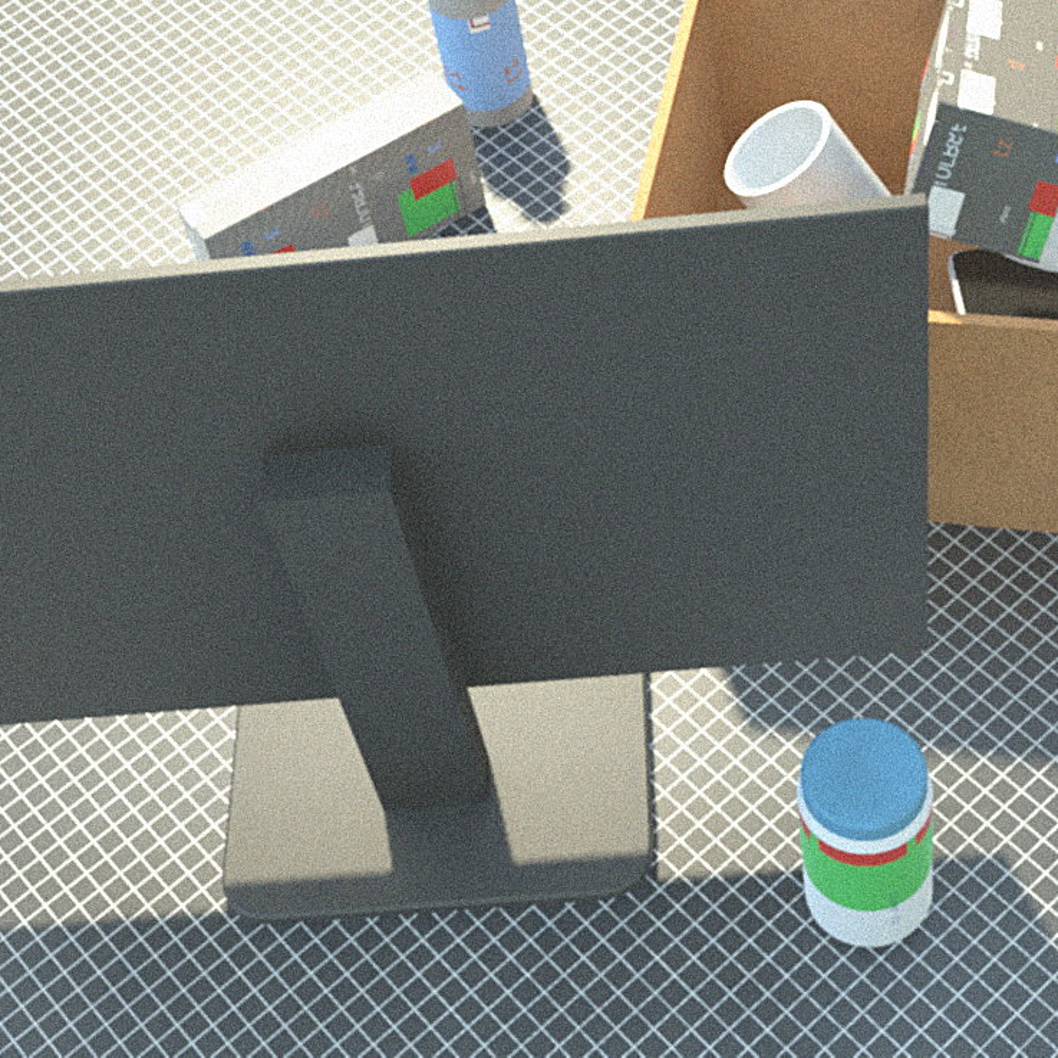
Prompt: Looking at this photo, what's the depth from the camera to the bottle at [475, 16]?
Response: 1366 mm

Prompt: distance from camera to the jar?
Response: 965 mm

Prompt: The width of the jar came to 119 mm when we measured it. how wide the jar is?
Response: 119 mm

